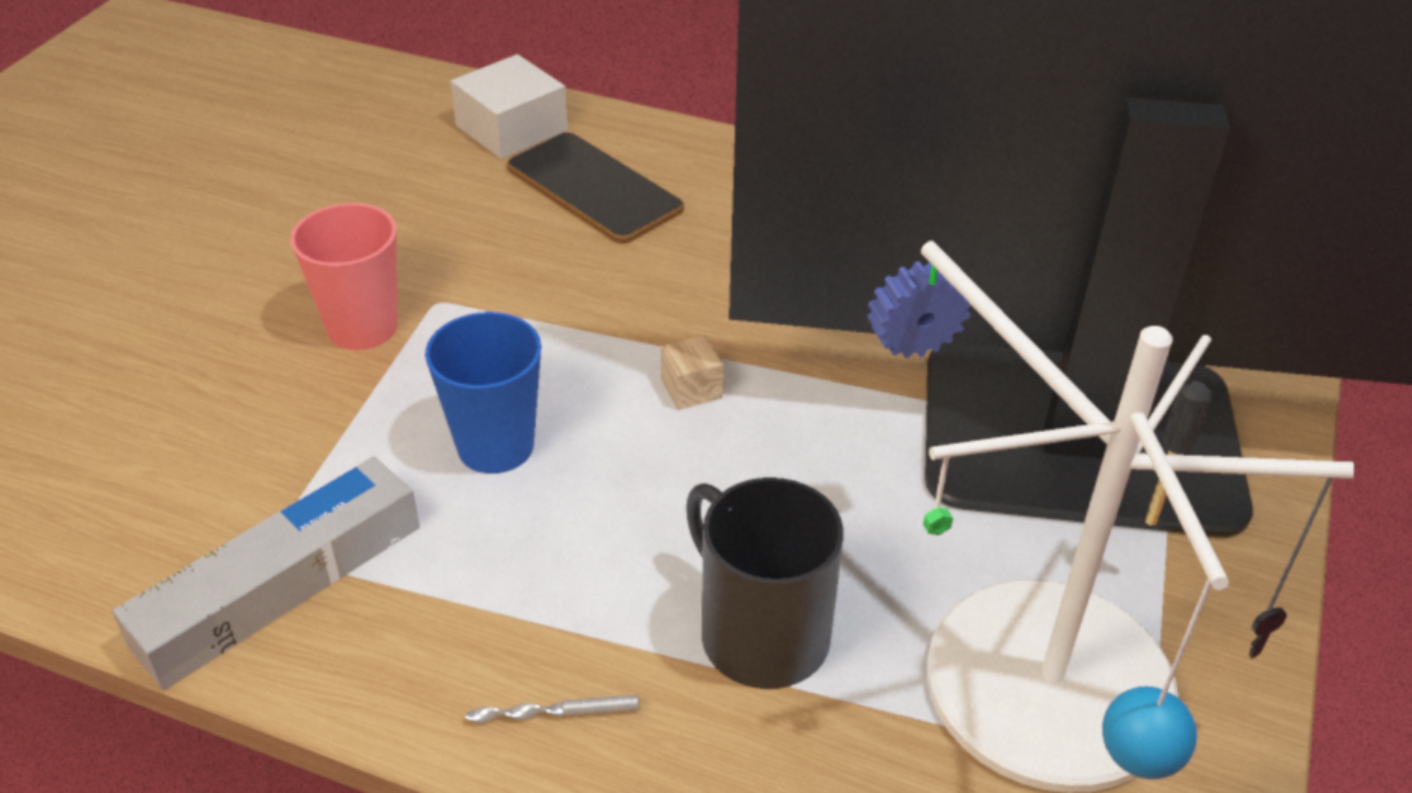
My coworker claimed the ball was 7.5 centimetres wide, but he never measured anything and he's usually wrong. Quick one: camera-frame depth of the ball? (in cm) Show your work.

Real size ≈ 4.1 cm
Opposite edges: (1102, 732), (1195, 732)
Size in pixels = 1195 − 1102 = 93 px
Focal length ≈ 1390 px
Depth = focal length × real size / size in pixels = 1390 × 4.1 / 93 = 61.3 cm
